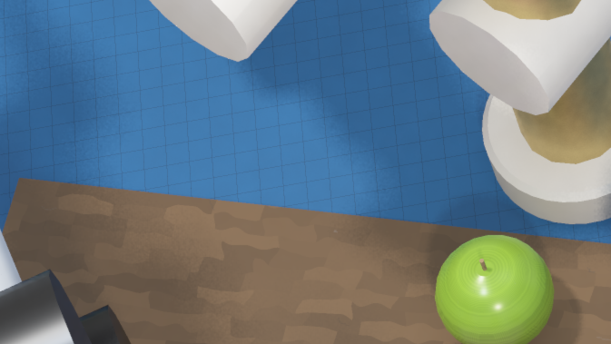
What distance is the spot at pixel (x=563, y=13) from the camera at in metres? about 1.95 m
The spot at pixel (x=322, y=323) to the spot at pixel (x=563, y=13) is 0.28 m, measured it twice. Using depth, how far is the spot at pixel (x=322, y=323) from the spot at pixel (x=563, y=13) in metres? 0.28 m
